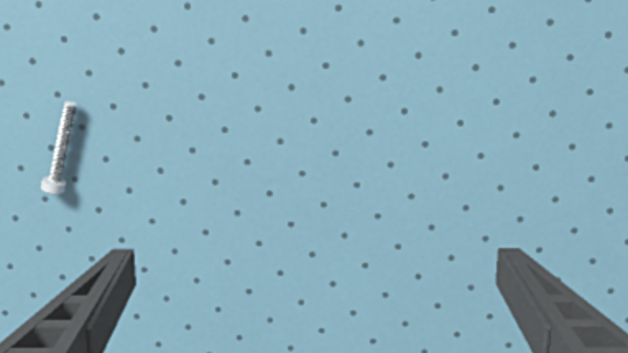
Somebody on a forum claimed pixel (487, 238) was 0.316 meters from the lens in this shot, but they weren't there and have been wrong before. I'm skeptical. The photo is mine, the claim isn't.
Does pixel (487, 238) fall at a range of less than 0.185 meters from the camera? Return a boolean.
False
